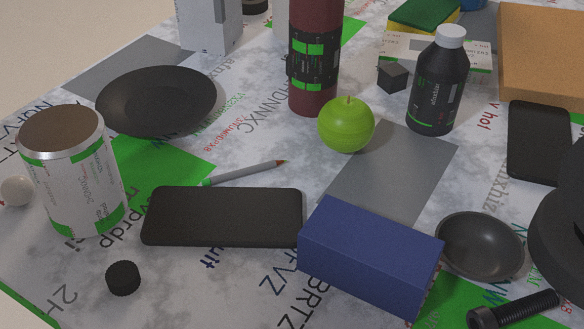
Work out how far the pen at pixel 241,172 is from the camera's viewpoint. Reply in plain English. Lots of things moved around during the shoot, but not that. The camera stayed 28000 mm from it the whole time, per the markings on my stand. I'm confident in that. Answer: About 551 mm, going by the photo. Is 28000 mm a typo?
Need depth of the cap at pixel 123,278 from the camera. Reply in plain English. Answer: Roughly 444 mm.
